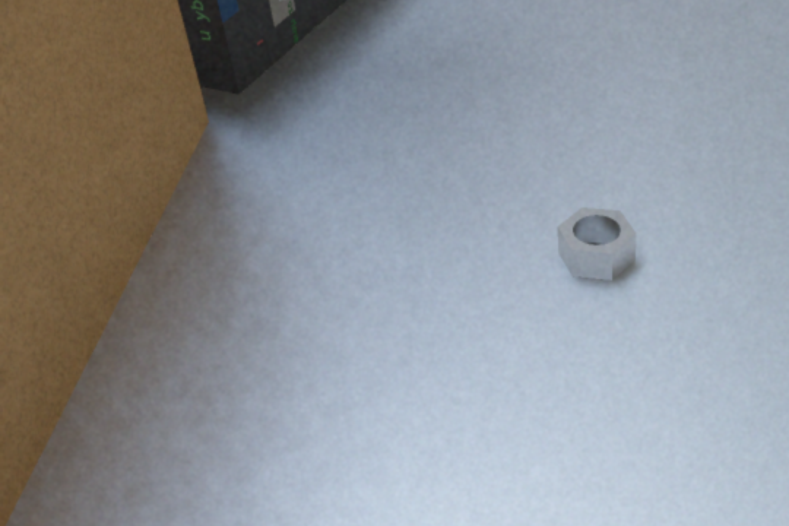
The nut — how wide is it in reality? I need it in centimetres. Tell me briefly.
Around 1.4 centimetres across.
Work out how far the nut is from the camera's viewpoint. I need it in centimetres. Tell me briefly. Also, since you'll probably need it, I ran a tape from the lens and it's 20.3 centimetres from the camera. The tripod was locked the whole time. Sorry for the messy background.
The depth is 20.3 centimetres.
